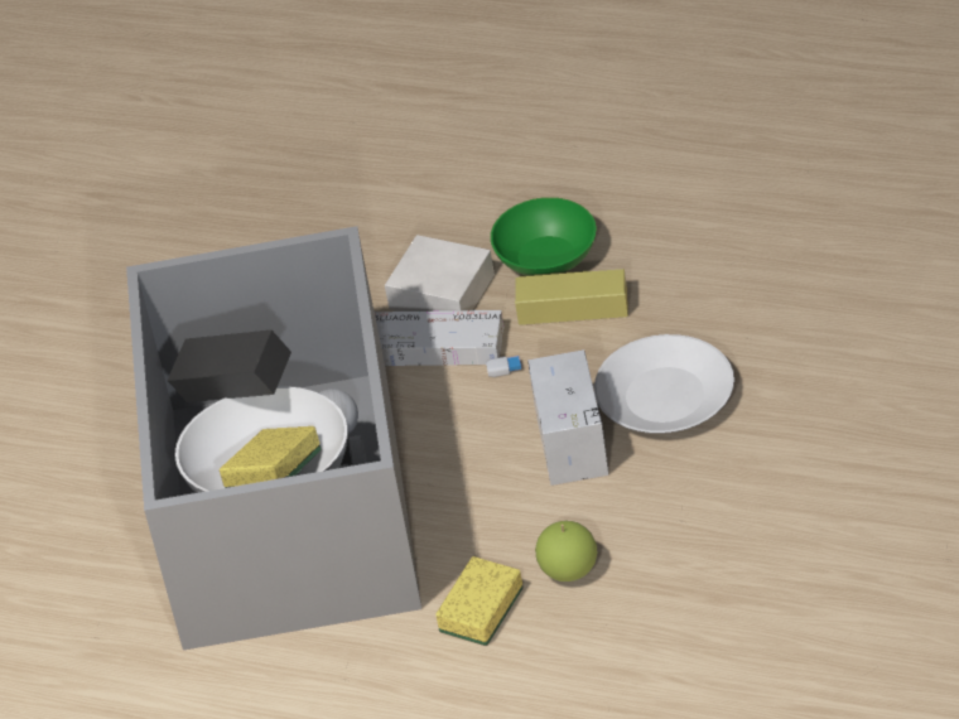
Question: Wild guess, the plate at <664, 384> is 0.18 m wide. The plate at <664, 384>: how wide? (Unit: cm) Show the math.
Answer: Depth ≈ 381.4 cm
Edge pixels: (594, 383), (732, 383)
Size in the image = 732 - 594 = 138 px
Focal length ≈ 3420 px
Actual size = depth * size in the image / focal length = 381.4 * 138 / 3420 = 15.4 cm
